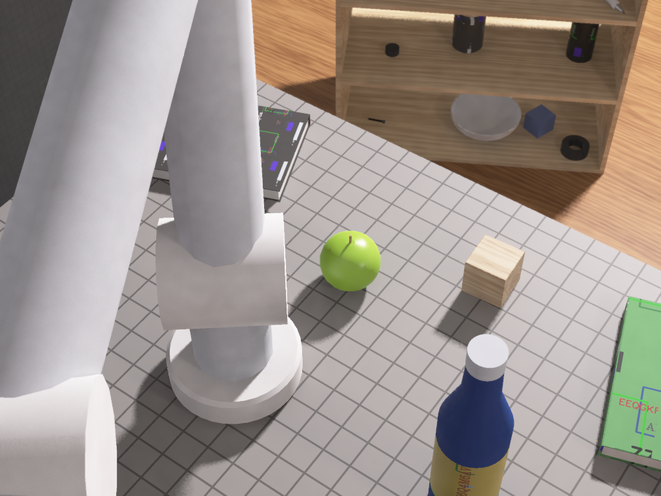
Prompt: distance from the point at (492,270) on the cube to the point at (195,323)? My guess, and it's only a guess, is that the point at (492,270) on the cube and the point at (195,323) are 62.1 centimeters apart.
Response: 31.9 centimeters

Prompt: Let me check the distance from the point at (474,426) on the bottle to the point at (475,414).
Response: 1.1 centimeters

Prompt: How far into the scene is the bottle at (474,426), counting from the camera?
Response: 83.9 centimeters

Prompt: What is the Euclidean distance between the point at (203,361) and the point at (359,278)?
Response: 18.5 centimeters

